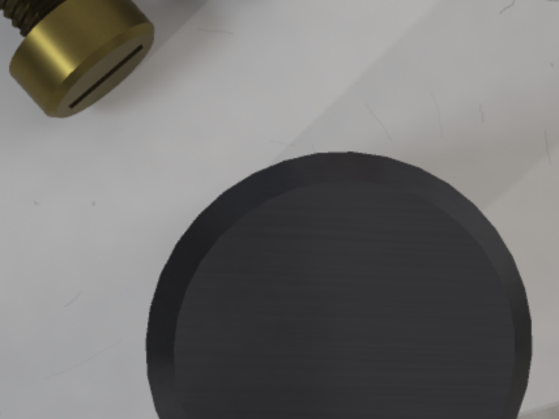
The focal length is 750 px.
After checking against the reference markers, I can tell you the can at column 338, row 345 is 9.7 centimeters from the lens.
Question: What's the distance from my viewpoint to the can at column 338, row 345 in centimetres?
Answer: 9.7 centimeters

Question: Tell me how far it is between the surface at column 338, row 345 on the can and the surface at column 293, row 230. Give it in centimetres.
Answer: 1.6 centimeters

